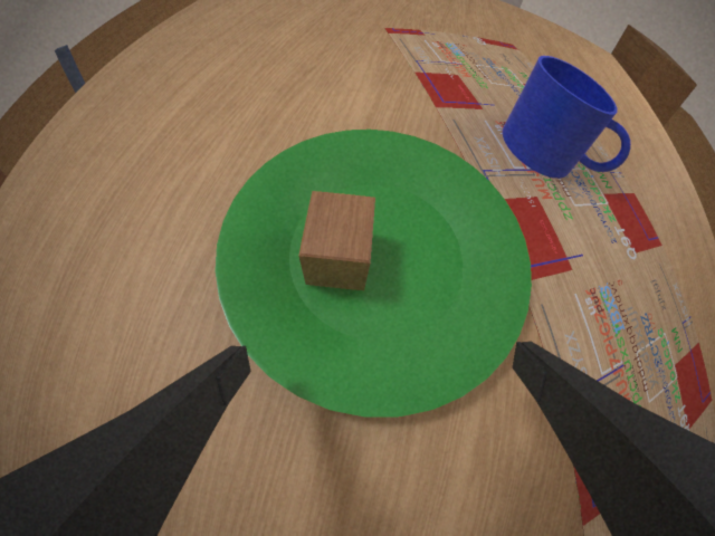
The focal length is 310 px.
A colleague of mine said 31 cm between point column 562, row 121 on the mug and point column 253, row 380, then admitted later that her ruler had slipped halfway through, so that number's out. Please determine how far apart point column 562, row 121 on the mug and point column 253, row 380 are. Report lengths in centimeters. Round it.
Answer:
Approx. 29 cm.
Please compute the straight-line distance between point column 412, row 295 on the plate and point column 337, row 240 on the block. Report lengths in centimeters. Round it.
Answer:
Approx. 6 cm.
